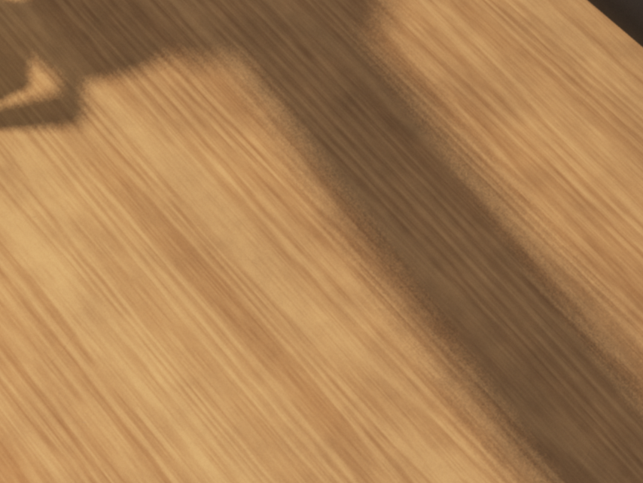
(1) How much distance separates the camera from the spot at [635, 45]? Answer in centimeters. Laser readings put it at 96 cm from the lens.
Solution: 96
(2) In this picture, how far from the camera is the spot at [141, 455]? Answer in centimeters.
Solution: 73.9
